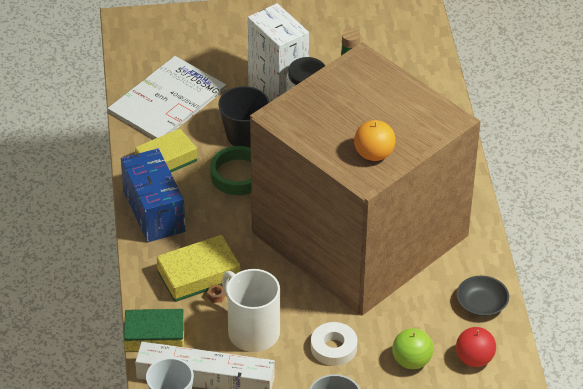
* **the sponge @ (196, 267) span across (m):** 0.08
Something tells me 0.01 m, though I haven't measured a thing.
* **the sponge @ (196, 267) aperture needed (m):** 0.08
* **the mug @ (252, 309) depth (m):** 2.83
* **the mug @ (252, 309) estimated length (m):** 0.13
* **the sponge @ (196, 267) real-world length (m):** 0.12
